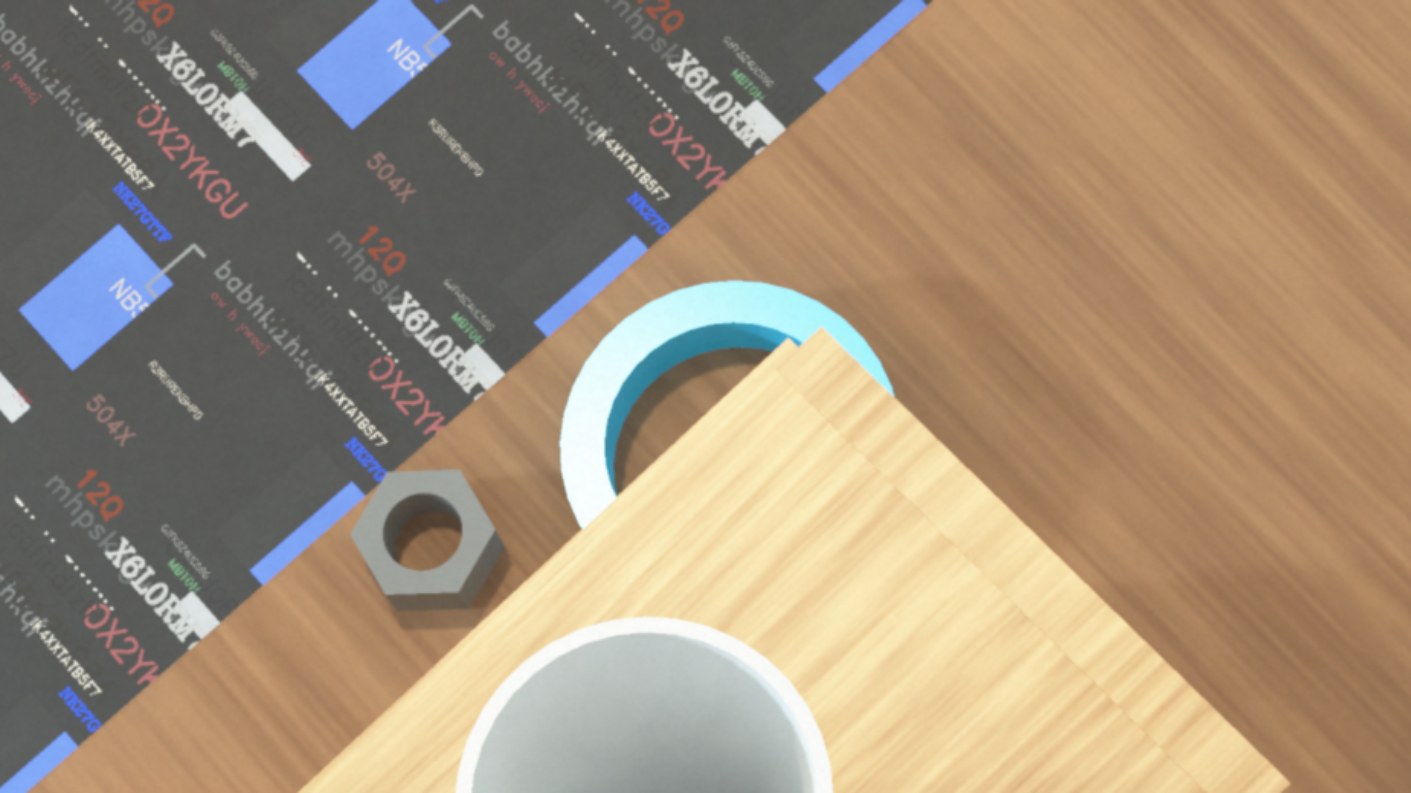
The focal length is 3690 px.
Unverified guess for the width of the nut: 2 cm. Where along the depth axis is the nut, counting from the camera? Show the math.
Real size ≈ 3.8 cm
Edges: (374, 572), (481, 508)
Size in the image = √((481 − 374)² + (572 − 508)²) = 125 px
Distance = focal length × real size ÷ size in the image = 3690 × 3.8 ÷ 125 = 112.2 cm
